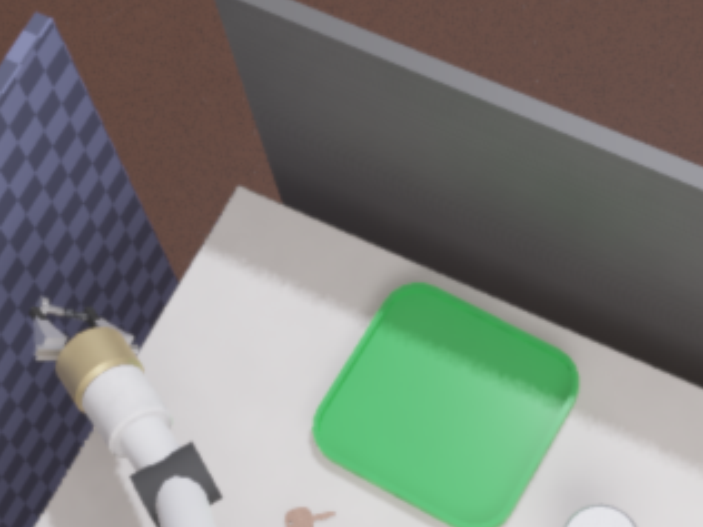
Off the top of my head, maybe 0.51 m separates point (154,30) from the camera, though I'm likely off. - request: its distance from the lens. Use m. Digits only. 3.01
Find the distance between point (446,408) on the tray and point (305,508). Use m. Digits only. 0.17
